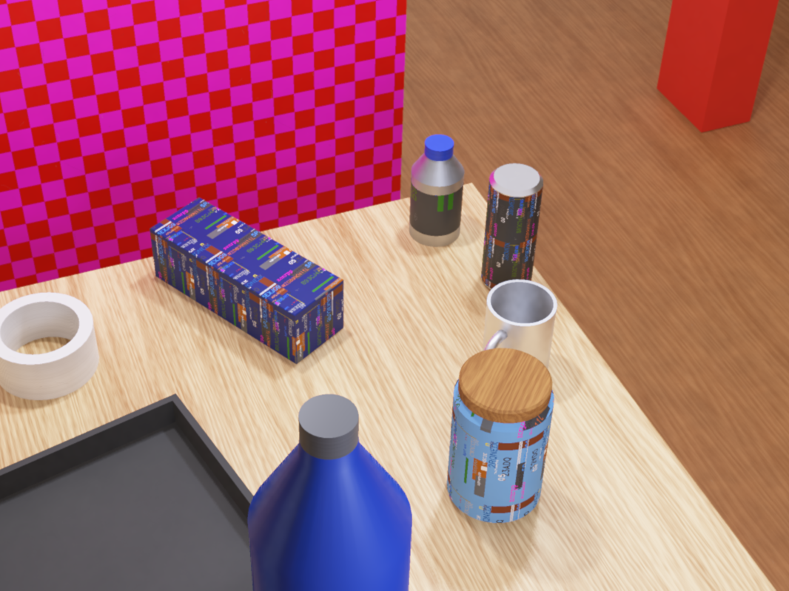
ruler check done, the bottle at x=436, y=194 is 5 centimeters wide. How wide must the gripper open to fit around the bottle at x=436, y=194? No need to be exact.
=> 5 centimeters
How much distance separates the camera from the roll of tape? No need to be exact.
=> 121 centimeters
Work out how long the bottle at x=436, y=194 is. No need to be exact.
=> 11 centimeters
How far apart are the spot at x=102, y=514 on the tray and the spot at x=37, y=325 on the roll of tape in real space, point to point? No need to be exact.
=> 23 centimeters
